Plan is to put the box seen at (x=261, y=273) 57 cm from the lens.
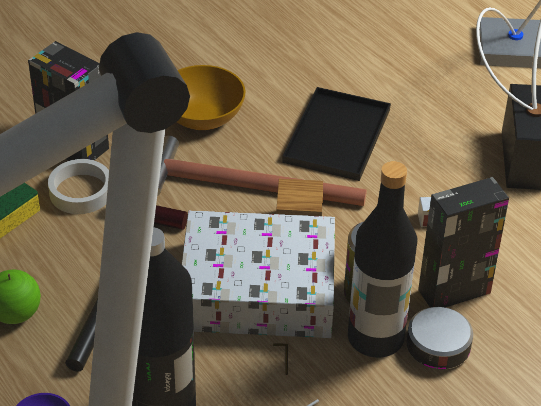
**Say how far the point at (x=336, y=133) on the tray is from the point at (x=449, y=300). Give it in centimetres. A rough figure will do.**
38

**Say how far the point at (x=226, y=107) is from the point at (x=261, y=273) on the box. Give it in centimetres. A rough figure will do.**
42

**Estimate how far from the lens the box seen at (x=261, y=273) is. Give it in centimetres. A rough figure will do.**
179

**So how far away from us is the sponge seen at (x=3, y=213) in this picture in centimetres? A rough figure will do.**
190

